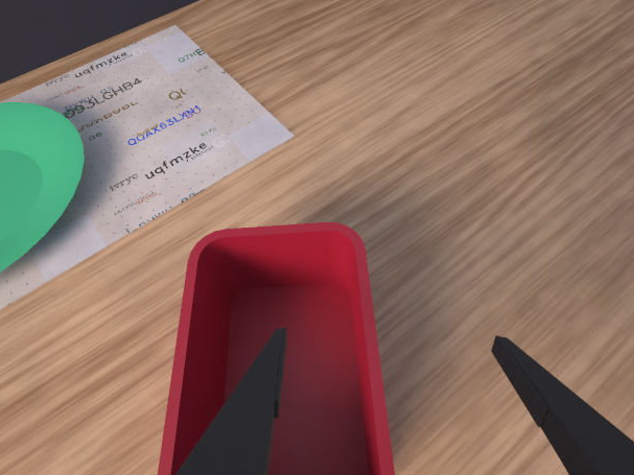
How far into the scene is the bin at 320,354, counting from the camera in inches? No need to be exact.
10 inches
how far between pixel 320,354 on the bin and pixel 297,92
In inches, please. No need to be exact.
10 inches
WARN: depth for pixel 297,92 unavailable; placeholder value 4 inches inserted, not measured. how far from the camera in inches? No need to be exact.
15 inches
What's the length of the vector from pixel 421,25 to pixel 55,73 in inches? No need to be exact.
16 inches
